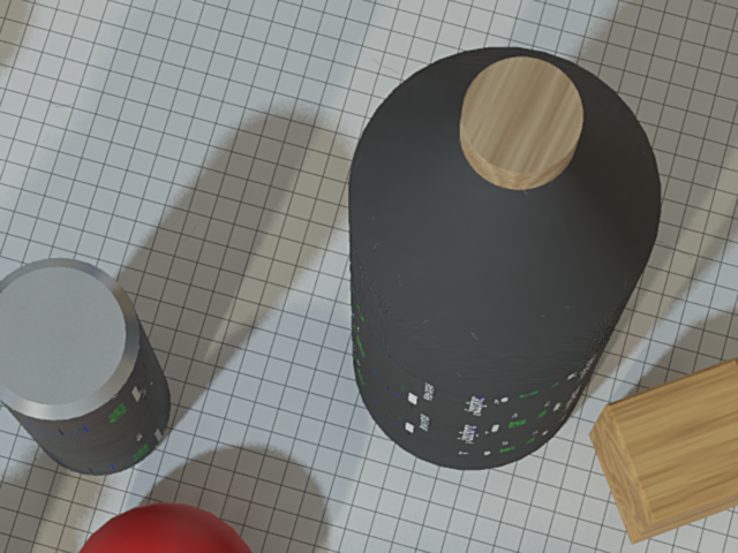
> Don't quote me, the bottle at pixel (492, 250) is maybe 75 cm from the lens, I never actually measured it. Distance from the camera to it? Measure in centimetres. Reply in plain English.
62.8 centimeters, roughly.
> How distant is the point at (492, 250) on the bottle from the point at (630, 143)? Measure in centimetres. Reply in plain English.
Looks like 5.6 centimeters.
